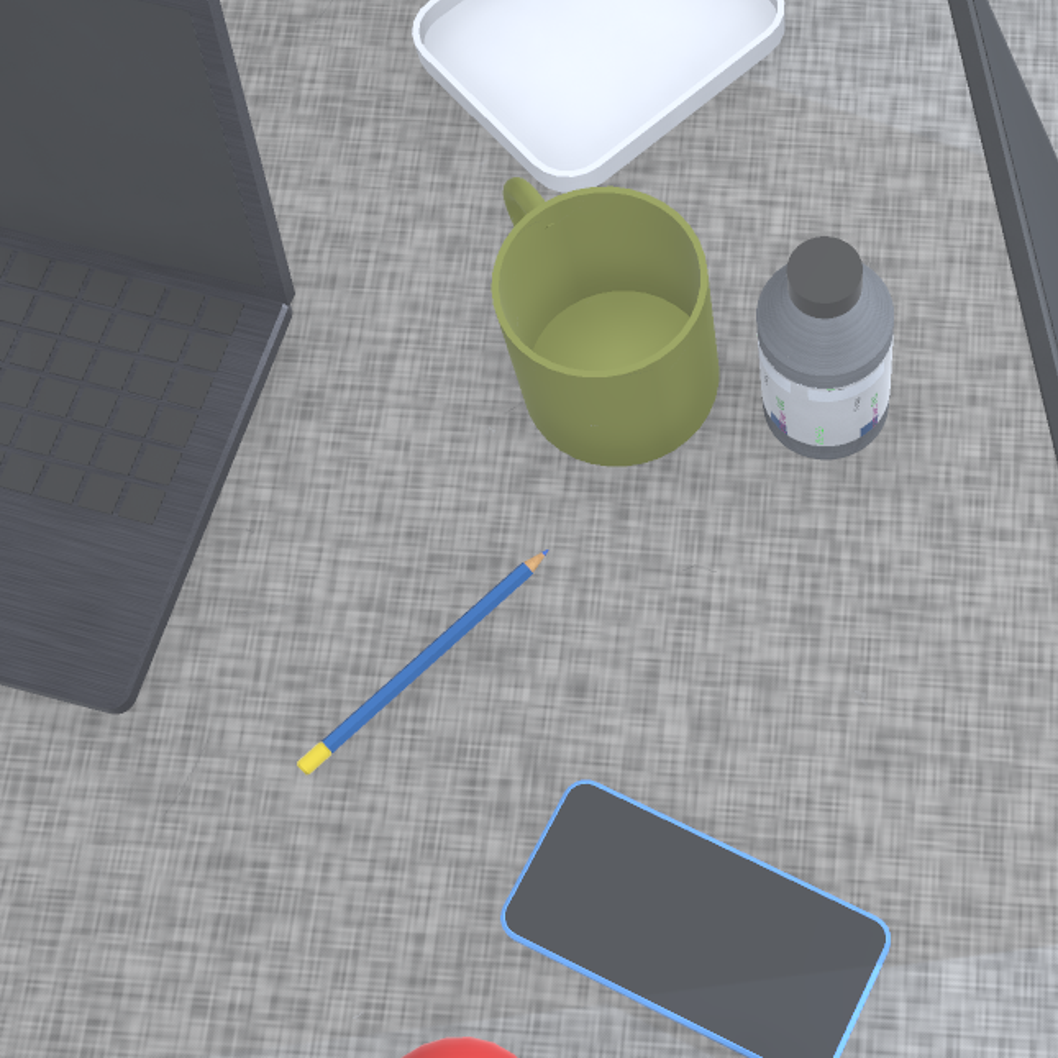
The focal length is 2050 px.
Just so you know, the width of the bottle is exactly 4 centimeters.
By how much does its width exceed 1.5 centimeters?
2.5 centimeters
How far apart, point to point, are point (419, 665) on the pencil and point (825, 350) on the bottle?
Approximately 16.3 centimeters
